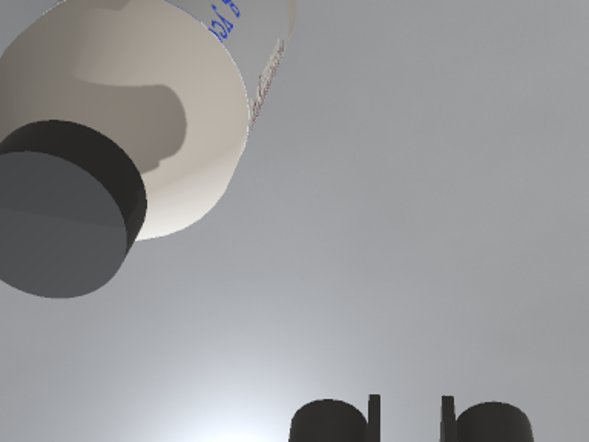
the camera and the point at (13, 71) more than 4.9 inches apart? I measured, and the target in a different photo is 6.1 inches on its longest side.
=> yes
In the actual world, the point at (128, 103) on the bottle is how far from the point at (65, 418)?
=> 8.9 inches
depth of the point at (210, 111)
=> 7.6 inches
